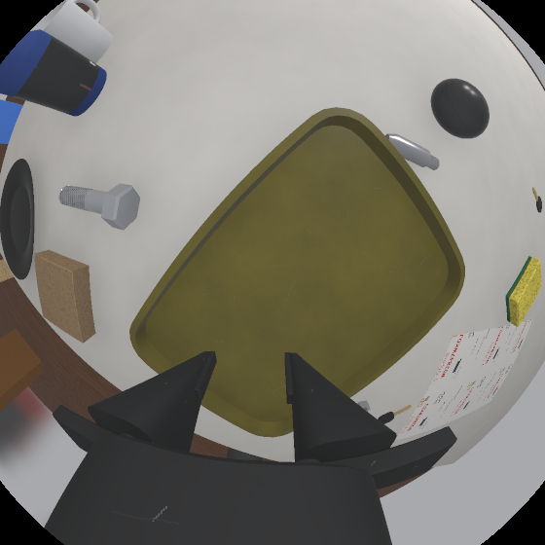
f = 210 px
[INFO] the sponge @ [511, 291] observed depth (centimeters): 15.7
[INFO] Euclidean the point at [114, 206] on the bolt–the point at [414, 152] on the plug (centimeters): 22.4
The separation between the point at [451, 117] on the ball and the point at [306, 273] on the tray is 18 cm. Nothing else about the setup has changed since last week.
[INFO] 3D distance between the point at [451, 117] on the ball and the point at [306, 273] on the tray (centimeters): 18
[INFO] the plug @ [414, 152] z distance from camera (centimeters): 11.8
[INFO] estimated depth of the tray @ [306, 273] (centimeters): 15.7
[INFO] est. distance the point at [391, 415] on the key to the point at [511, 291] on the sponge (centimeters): 23.8
